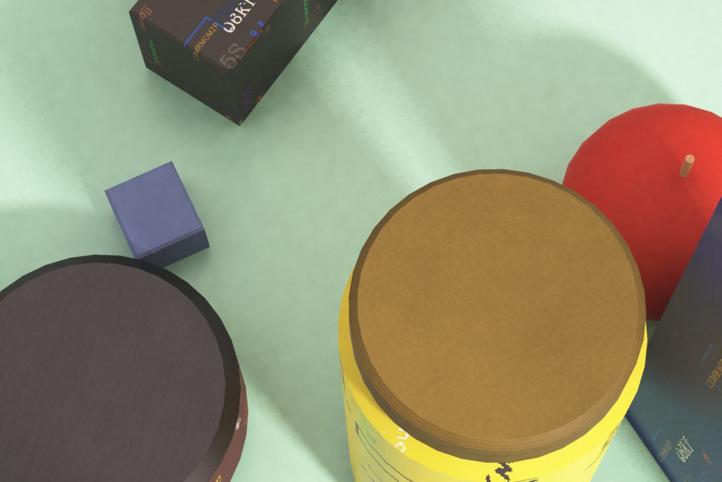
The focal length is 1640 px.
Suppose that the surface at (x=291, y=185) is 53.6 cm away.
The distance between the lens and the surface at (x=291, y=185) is 53.6 cm.
